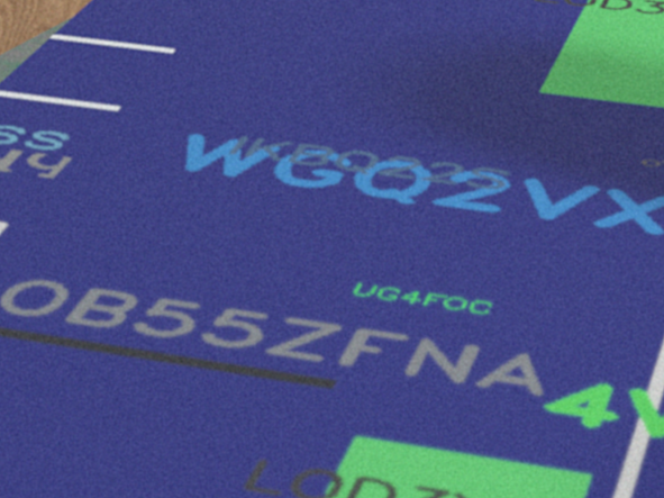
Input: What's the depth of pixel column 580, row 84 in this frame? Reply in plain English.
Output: Measured from the camera, pixel column 580, row 84 is 24 cm away.
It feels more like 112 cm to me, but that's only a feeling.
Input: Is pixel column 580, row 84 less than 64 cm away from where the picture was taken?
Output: yep
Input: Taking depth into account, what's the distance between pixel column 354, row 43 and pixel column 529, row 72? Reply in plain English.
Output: Measured in 3D, the distance from pixel column 354, row 43 to pixel column 529, row 72 is 2 cm.
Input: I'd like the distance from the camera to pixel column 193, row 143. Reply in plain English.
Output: The depth at pixel column 193, row 143 is 22 cm.
